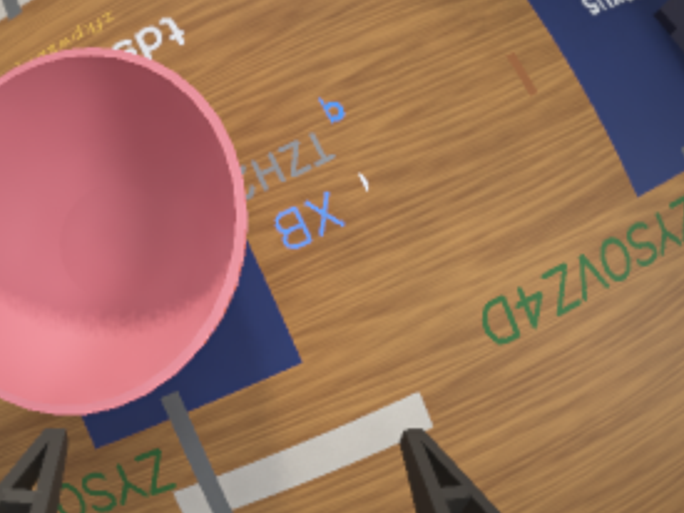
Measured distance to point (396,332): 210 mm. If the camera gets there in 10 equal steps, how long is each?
21 mm

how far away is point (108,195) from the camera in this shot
207 mm

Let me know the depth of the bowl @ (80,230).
206 mm

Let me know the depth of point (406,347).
210 mm

